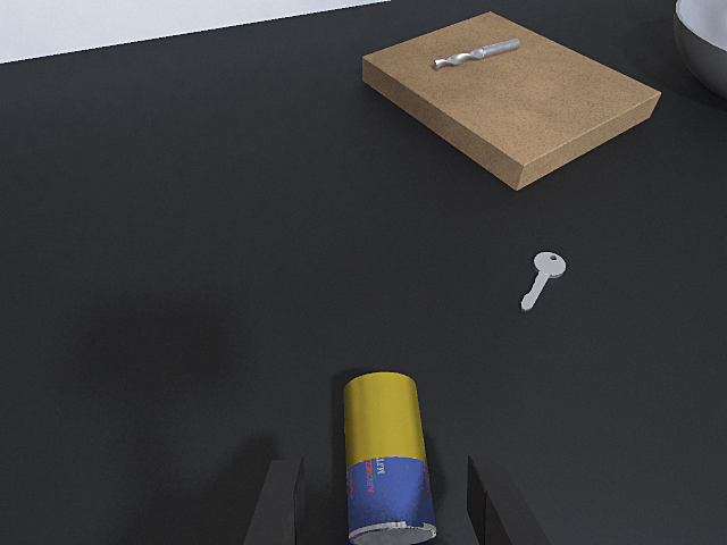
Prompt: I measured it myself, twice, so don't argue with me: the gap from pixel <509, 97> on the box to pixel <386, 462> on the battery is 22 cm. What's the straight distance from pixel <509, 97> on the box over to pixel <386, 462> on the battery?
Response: 22 cm

